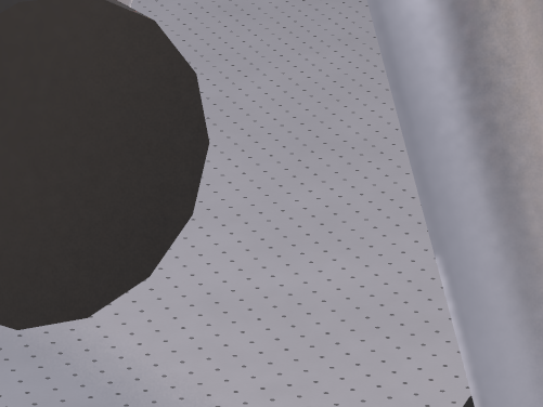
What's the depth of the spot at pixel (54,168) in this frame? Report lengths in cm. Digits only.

36.4

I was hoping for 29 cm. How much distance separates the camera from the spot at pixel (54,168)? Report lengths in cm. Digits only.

36.4

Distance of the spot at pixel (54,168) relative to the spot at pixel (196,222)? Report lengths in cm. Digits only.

72.7

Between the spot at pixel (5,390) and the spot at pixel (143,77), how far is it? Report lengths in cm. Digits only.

56.1

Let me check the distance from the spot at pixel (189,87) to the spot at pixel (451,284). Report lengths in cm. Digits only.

20.5

